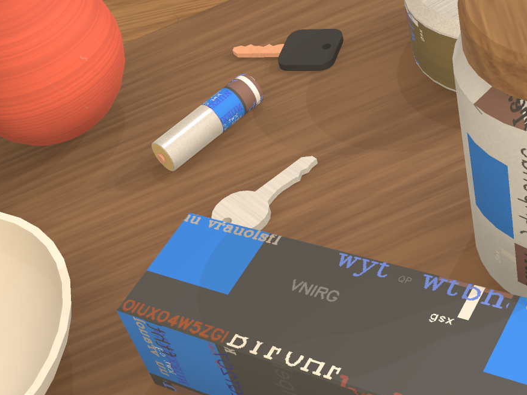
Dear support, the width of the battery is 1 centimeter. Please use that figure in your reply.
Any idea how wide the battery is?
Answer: 1 centimeter
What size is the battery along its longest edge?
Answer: 3.8 centimeters
